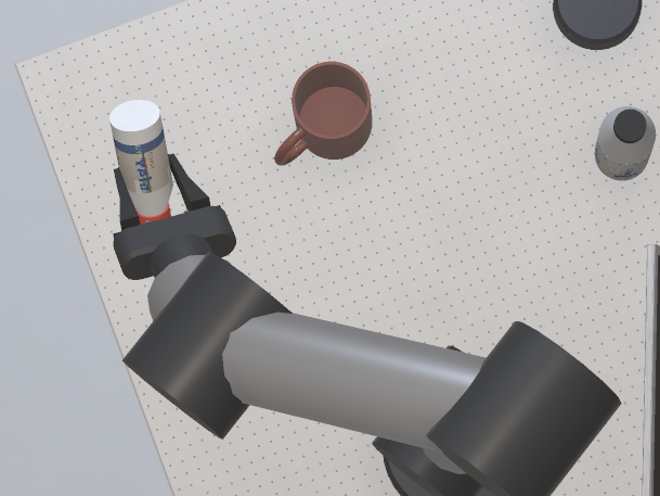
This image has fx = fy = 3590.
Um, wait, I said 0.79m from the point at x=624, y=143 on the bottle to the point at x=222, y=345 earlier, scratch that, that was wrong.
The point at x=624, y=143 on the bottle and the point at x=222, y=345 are 0.6m apart.
